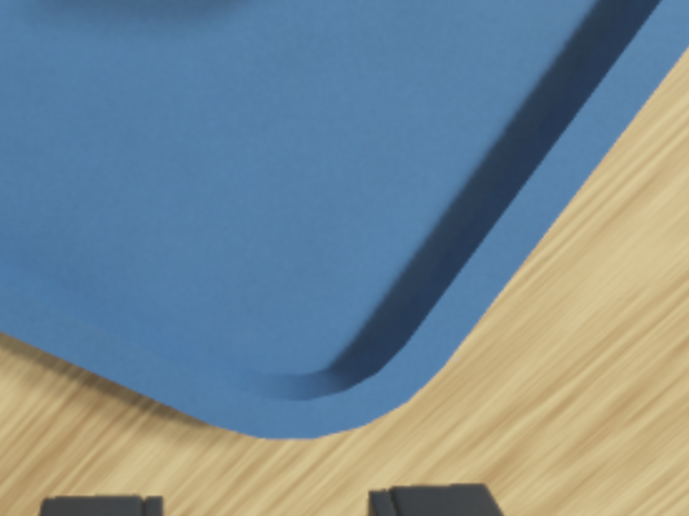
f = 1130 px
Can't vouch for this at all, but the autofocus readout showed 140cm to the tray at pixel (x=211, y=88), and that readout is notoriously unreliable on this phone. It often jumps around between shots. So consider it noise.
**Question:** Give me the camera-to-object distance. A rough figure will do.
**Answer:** 17cm from the camera.

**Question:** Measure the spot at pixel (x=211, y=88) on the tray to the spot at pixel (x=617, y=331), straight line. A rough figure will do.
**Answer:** Around 8cm.

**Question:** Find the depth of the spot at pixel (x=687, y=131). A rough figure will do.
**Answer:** Depth: 19cm.

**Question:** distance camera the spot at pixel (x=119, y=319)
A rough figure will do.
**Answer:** Depth: 18cm.

